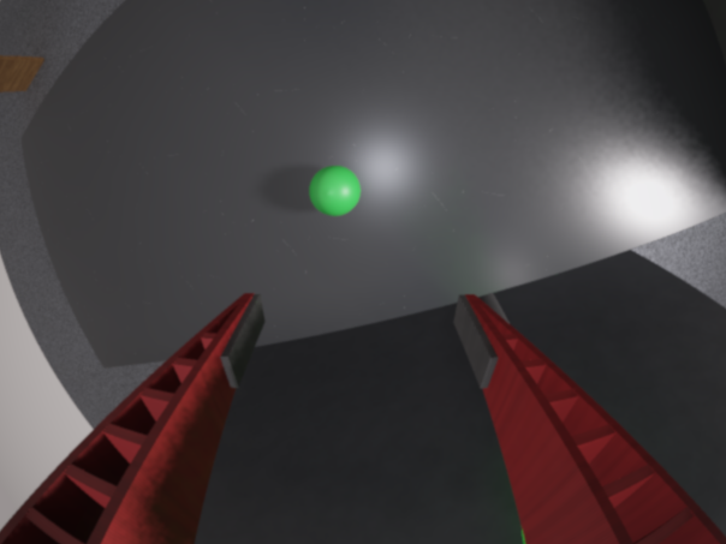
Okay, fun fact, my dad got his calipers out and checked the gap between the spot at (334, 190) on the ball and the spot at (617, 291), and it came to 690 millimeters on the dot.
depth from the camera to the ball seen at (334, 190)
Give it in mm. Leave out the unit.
279
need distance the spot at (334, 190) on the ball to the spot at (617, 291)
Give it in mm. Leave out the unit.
690
